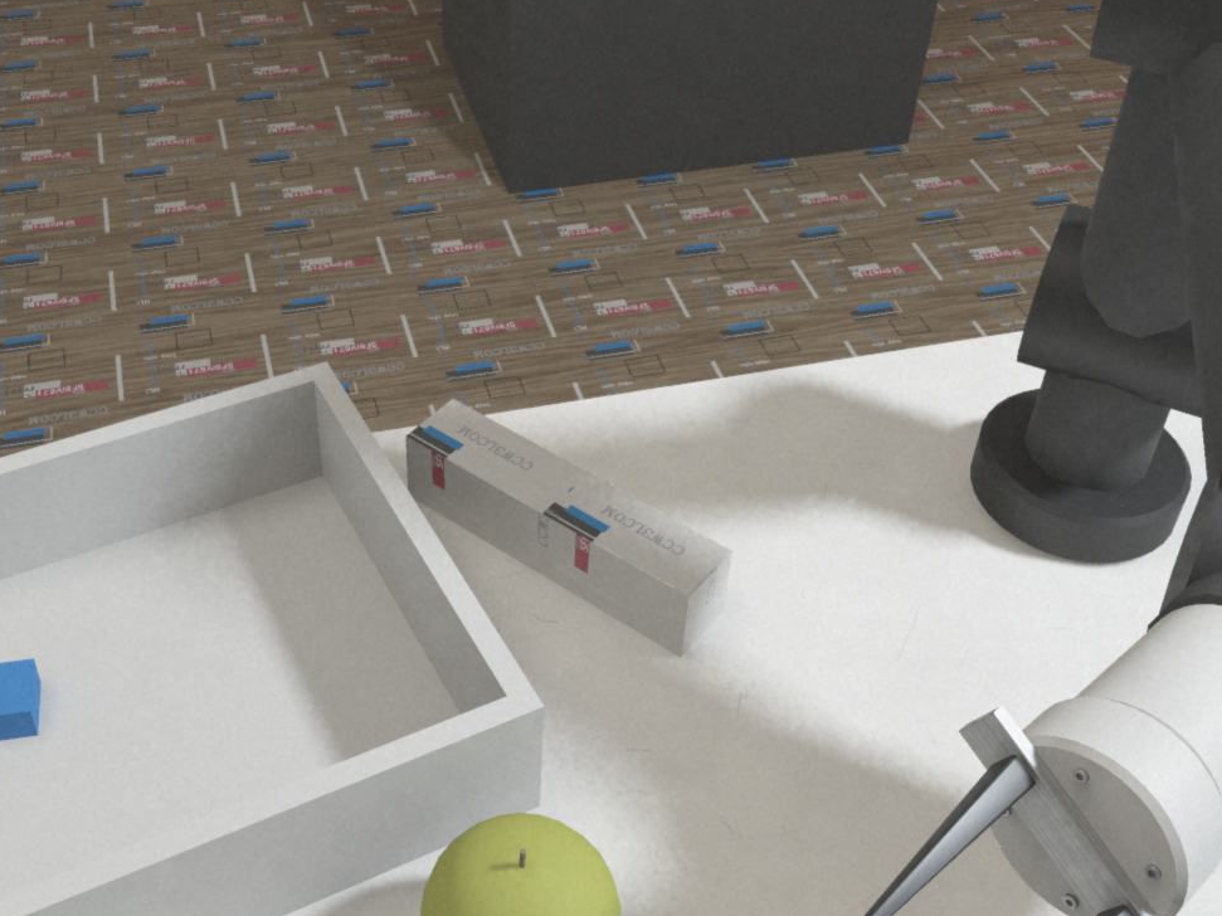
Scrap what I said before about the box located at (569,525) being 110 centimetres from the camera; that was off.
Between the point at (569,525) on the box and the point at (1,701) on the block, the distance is 29 centimetres.
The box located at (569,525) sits 79 centimetres from the camera.
